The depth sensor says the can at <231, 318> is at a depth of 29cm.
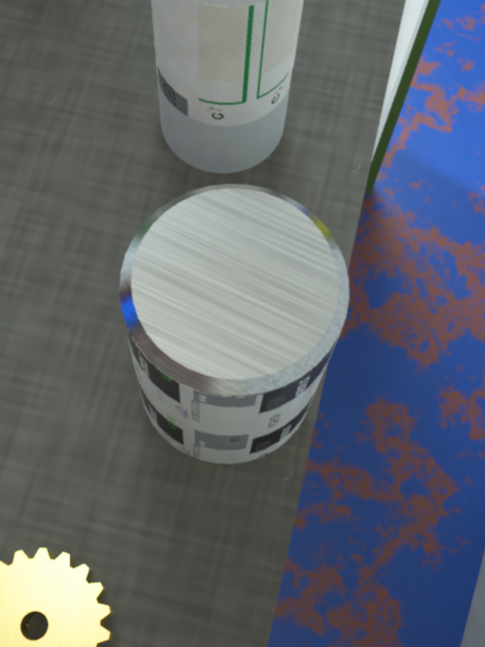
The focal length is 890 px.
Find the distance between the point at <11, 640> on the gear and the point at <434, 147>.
123.6cm
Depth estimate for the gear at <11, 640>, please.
34.5cm
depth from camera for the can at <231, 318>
29cm
